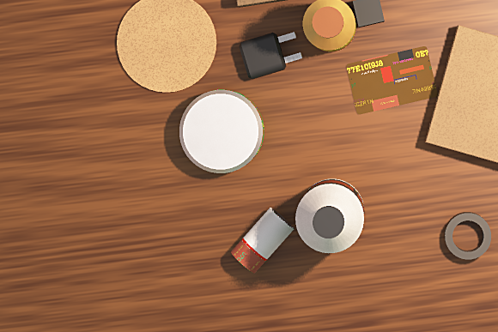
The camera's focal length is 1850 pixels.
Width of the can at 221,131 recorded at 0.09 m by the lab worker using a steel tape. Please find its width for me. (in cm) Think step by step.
True span = 9.0 cm (your figure)
No estimate is needed, so the answer is 9.0 cm.
